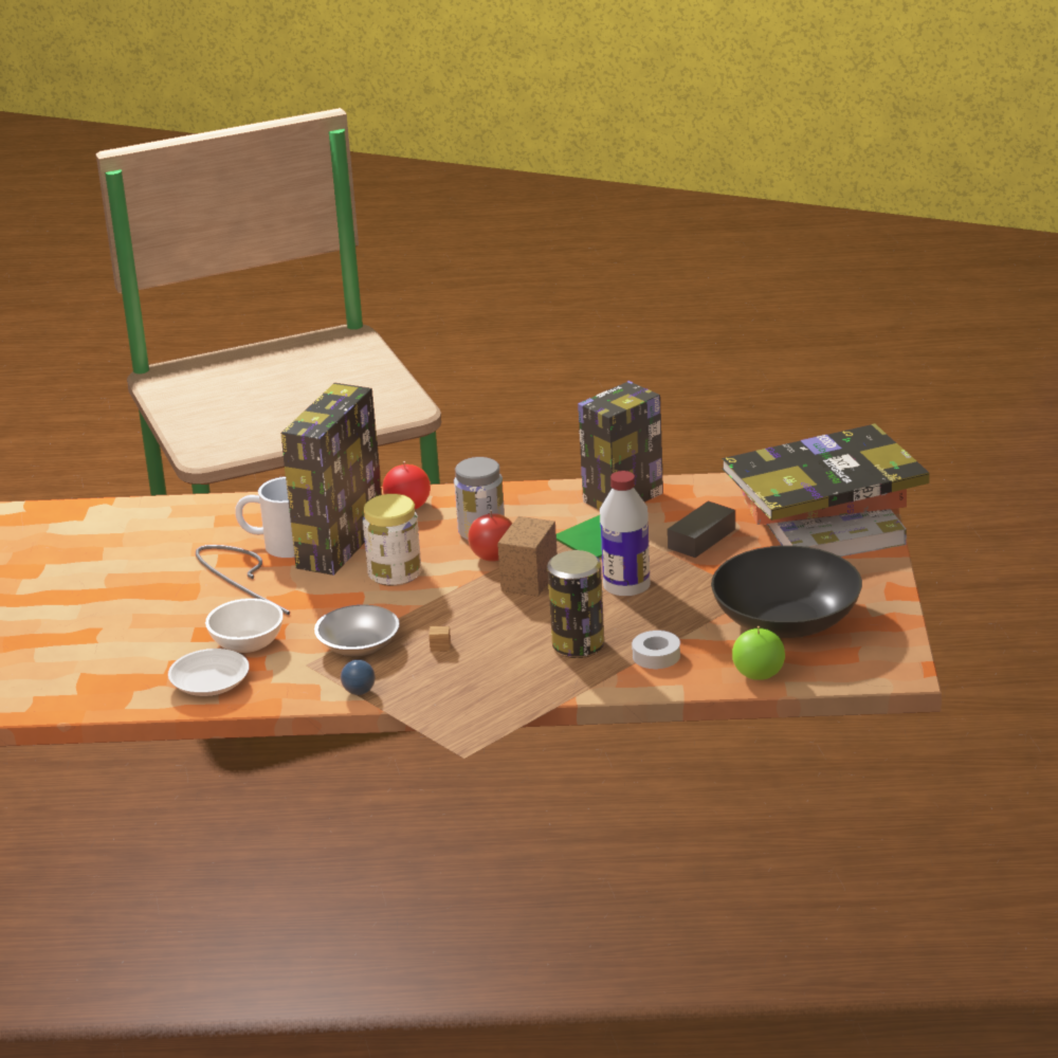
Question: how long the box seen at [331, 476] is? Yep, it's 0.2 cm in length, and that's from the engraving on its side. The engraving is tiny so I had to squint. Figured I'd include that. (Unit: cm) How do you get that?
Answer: 0.2 cm can't be right, so I'll go by the picture.
Depth ≈ 342.8 cm
Edges: (324, 391), (341, 567)
Span in the image = √((341 - 324)² + (567 - 391)²) = 177 px
Focal length ≈ 2580 px
True span = depth × span in the image / focal length = 342.8 × 177 / 2580 = 23.5 cm
